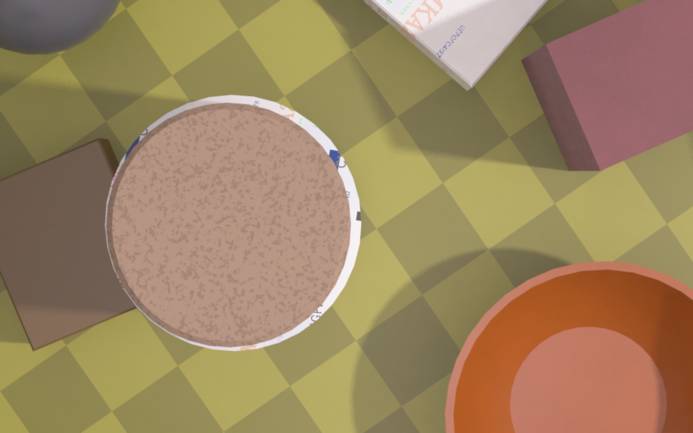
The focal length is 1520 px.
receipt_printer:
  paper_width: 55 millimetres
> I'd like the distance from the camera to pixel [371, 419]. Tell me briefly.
Roughly 582 millimetres.
